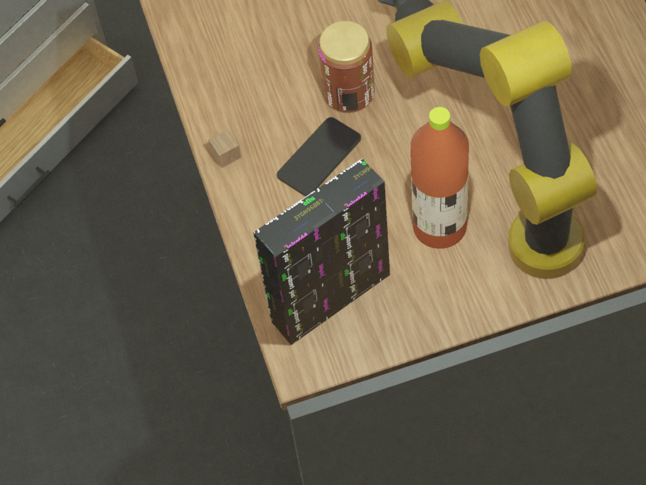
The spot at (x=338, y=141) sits 2.6m from the camera.
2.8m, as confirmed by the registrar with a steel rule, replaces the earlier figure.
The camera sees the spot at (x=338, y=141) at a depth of 2.8m.
